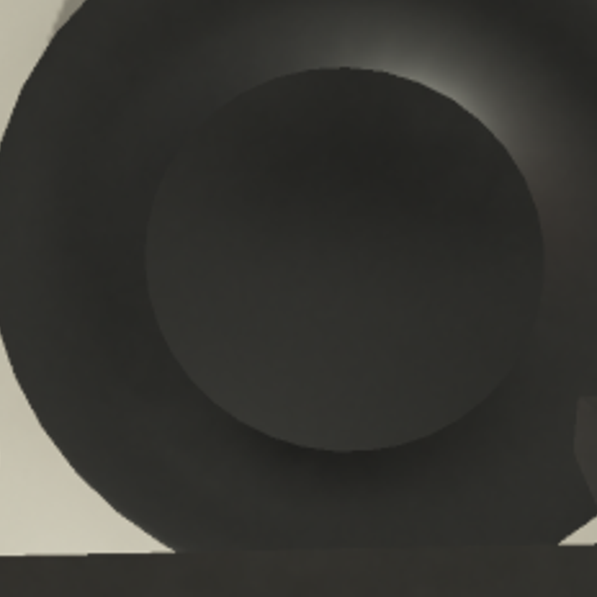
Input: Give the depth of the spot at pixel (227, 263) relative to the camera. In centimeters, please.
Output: 25
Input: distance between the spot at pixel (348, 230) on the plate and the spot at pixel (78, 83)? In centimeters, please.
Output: 8
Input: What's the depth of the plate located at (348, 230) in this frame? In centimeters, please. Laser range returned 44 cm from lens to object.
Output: 44
